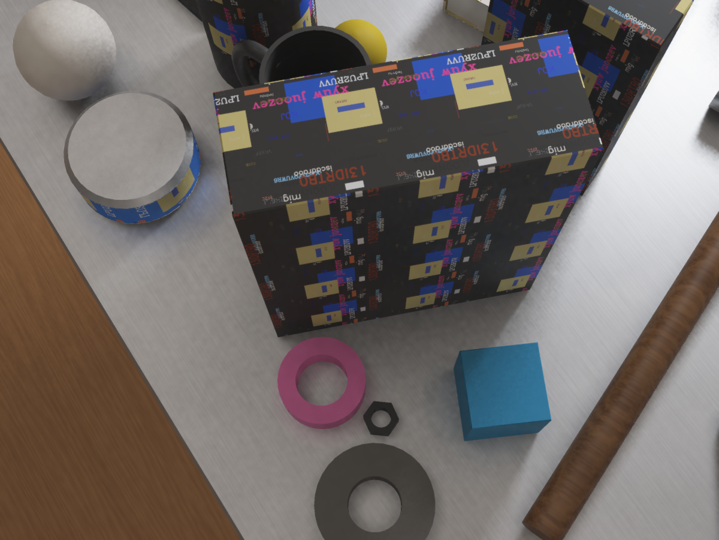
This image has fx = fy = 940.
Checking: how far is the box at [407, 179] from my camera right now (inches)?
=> 16.1 in.
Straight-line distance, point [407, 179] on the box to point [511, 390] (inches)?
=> 7.2 in.
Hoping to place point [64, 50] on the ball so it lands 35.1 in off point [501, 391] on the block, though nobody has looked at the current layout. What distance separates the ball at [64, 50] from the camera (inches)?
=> 23.7 in.
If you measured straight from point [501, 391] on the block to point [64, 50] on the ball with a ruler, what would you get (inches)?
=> 13.8 in.
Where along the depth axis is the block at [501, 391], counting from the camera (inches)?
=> 21.3 in.
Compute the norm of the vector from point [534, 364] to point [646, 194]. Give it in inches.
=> 6.4 in.
